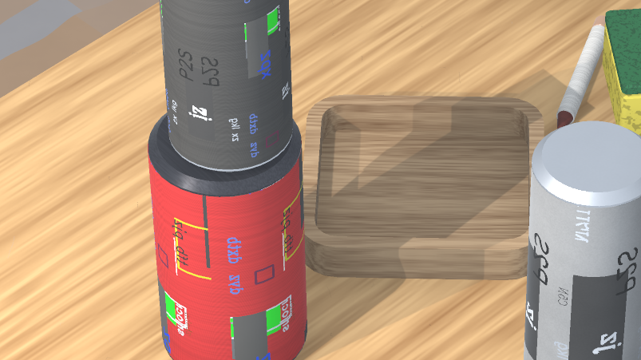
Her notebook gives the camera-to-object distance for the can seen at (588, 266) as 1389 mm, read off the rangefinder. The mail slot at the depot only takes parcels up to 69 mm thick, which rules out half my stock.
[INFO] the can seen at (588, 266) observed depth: 1389 mm.
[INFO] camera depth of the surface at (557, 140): 1391 mm.
